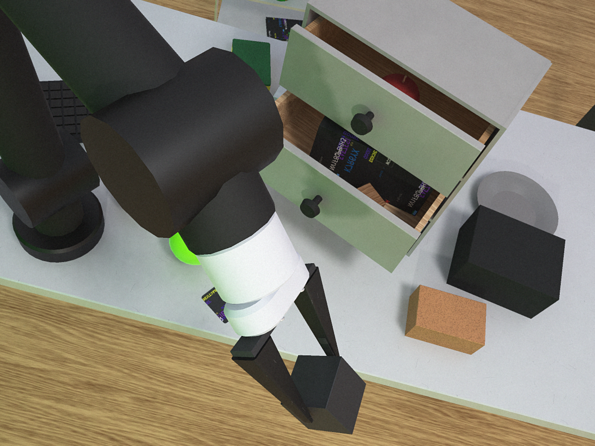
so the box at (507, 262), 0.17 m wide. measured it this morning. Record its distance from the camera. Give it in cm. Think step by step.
Actual span ≈ 17.0 cm (given)
Edges: (456, 241), (560, 284)
Apparent span = √((560 - 456)² + (284 - 241)²) = 113 px
Focal length ≈ 560 px
Depth = focal length × actual span / apparent span = 560 × 17.0 / 113 = 84.2 cm
